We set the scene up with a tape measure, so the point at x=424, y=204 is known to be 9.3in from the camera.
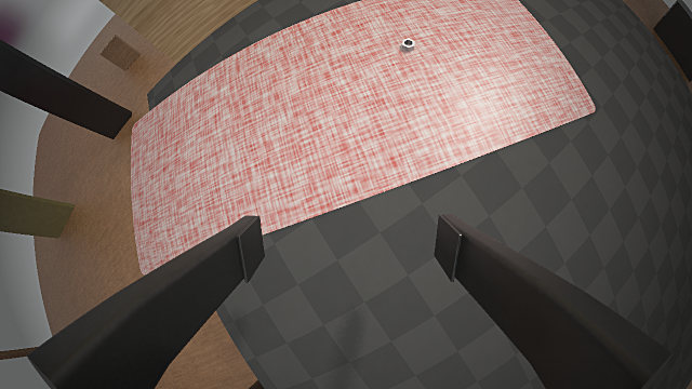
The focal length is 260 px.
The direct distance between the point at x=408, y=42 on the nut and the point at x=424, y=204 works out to 7.6in.
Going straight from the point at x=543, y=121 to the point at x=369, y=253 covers 9.5in.
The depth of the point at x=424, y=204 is 9.3in.
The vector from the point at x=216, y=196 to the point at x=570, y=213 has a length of 15.7in.
